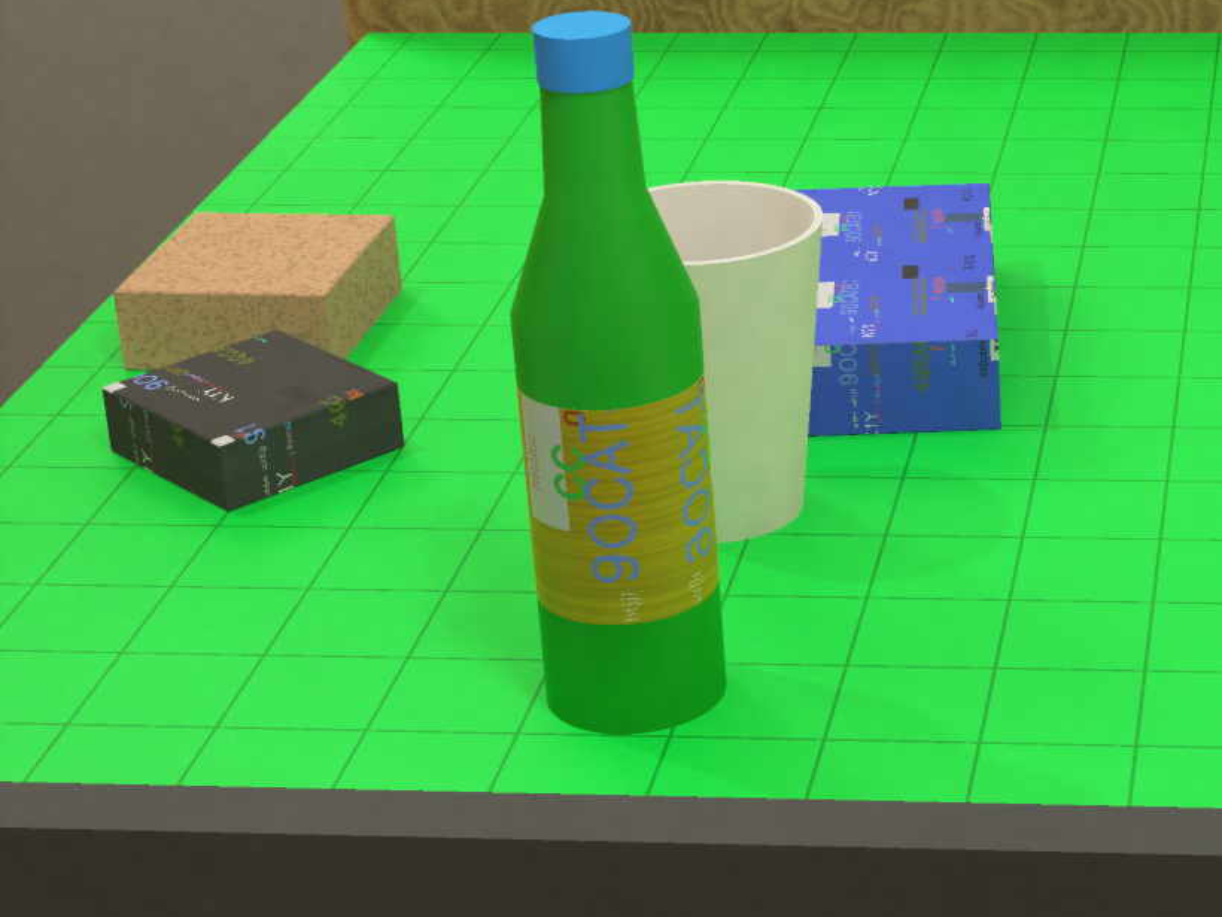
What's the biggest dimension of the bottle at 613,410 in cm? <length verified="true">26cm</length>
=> 26cm
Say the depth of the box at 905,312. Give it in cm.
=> About 139.1cm
